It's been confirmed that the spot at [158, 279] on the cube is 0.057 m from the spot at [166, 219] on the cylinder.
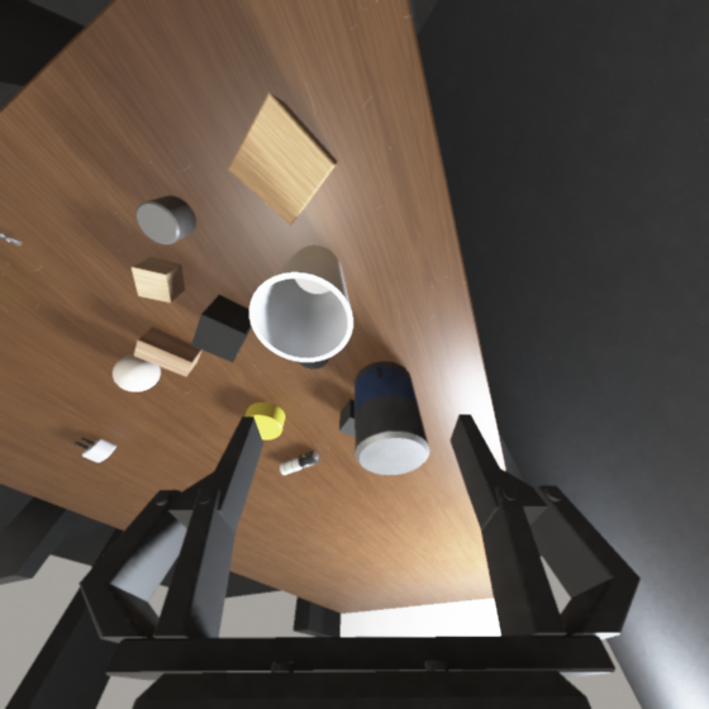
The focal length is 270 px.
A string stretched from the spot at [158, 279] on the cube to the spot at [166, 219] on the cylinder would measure 0.057 m.
